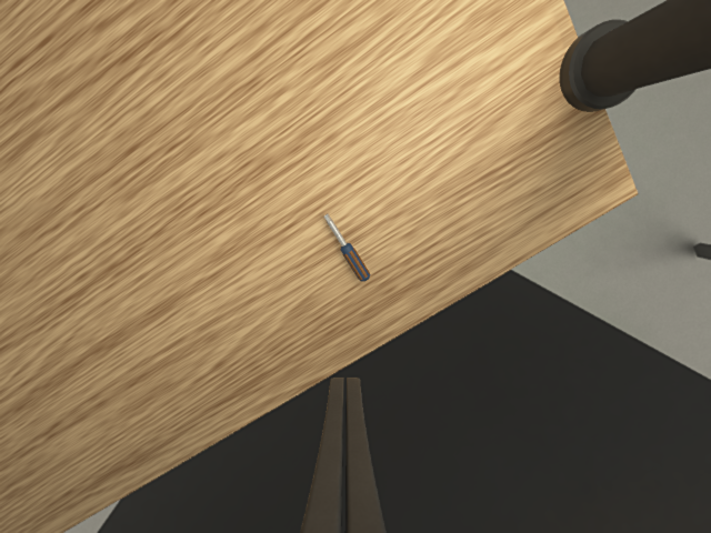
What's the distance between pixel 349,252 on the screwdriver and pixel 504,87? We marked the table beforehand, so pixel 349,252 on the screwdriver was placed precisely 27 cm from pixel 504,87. A string stretched from pixel 349,252 on the screwdriver to pixel 504,87 would measure 27 cm.
